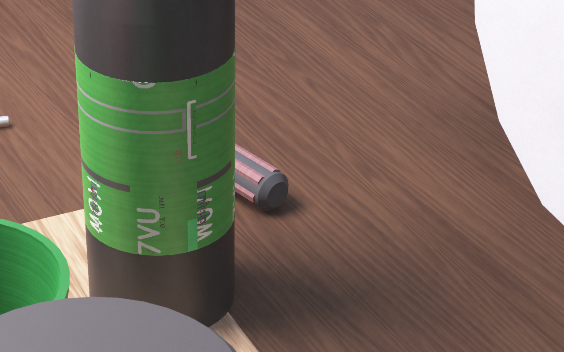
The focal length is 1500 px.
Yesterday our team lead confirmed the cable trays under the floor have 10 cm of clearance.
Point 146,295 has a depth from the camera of 59 cm.
